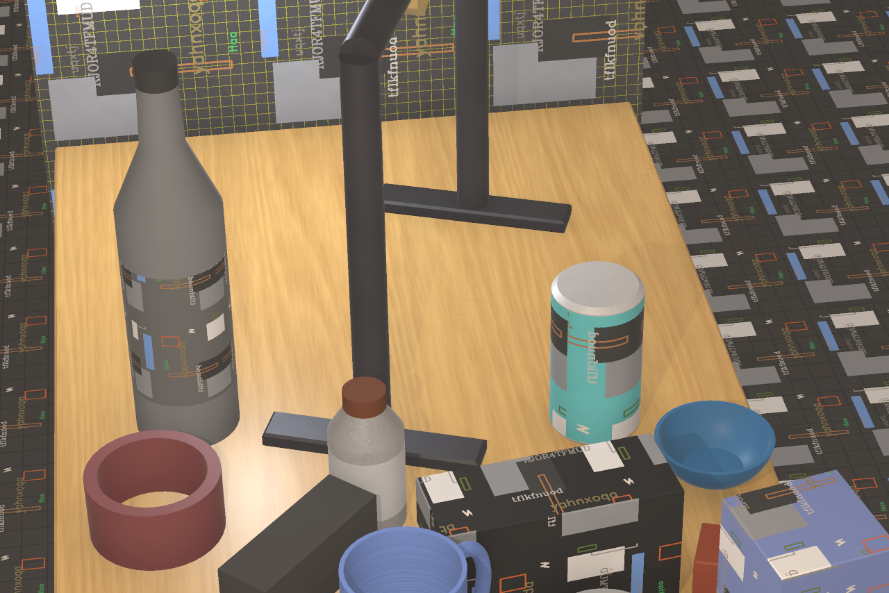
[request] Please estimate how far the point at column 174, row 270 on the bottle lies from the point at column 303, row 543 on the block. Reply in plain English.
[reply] approx 0.22m
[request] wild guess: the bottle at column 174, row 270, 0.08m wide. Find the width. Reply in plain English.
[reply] 0.07m, roughly.
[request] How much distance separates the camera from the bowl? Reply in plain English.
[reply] It's roughly 1.74m from the lens.
